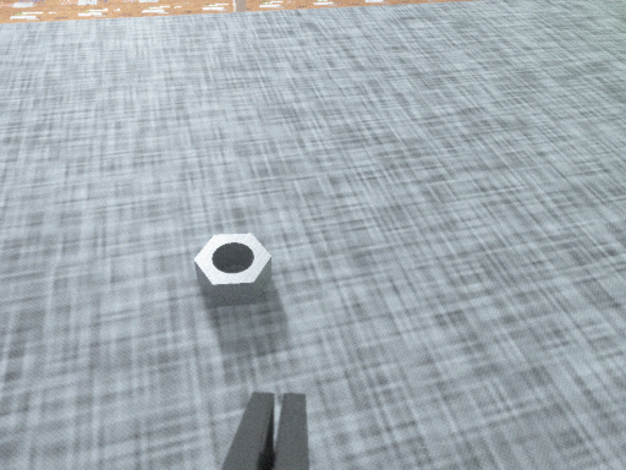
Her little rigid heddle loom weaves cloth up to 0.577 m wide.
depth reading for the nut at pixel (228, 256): 0.301 m
